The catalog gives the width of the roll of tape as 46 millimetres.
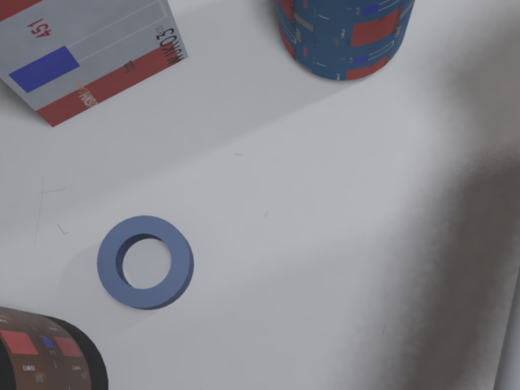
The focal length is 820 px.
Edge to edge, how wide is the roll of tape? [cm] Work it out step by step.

True size ~ 4.6 cm, as given
So the width is 4.6 cm.
